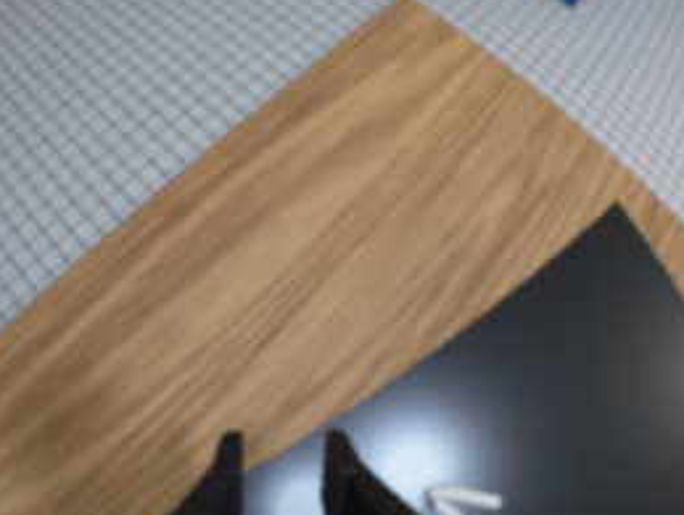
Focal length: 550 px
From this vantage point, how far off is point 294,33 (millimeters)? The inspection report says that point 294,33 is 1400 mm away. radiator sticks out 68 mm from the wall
1400 mm
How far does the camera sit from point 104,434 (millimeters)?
Approximately 269 mm
